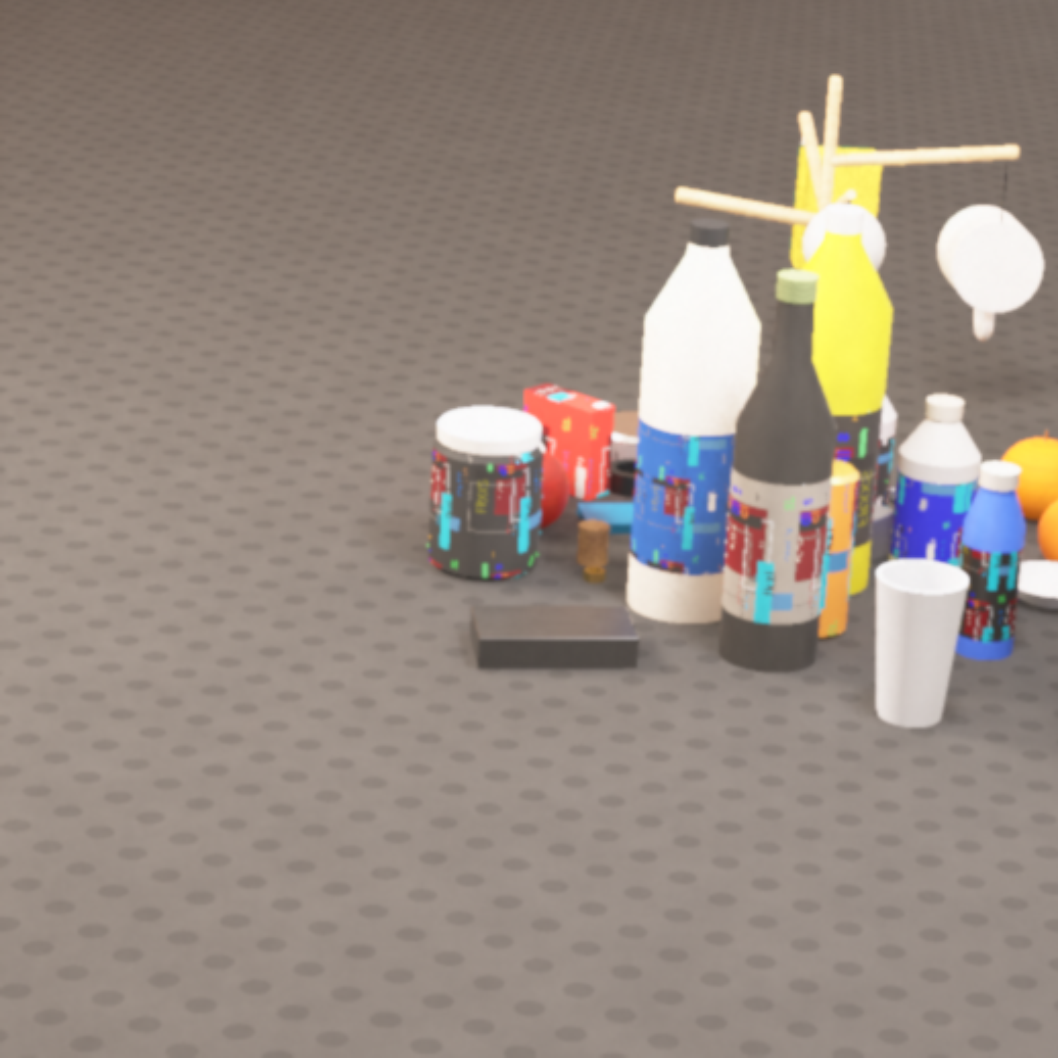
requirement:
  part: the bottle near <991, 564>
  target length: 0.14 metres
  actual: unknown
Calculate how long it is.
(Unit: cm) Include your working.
Distance from the camera ≈ 241.6 cm
Edge pixels: (981, 659), (1000, 462)
Span in pixels = √((1000 − 981)² + (659 − 462)²) = 198 px
Focal length ≈ 3140 px
Actual span = distance from the camera × span in pixels / focal length = 241.6 × 198 / 3140 = 15.2 cm
